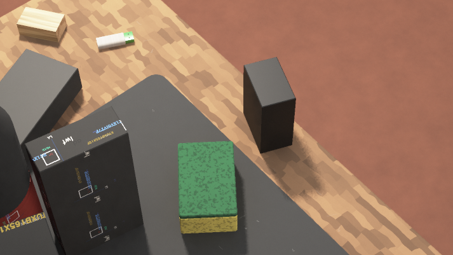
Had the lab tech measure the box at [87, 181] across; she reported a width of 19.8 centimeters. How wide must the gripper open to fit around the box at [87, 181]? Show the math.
Physical size ≈ 19.8 cm, as given
Answer: 19.8 cm
